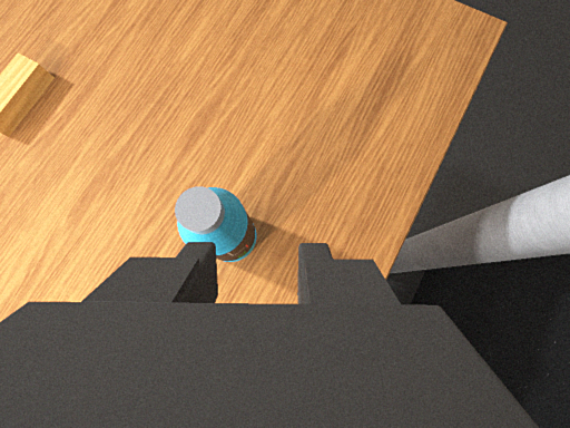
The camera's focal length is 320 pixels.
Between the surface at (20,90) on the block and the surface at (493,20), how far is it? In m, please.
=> 0.541
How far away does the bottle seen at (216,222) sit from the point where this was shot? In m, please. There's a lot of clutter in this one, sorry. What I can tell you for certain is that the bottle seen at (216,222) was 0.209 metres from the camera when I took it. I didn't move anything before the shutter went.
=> 0.209
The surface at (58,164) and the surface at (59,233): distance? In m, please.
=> 0.077
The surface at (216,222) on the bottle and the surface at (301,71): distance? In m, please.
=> 0.241
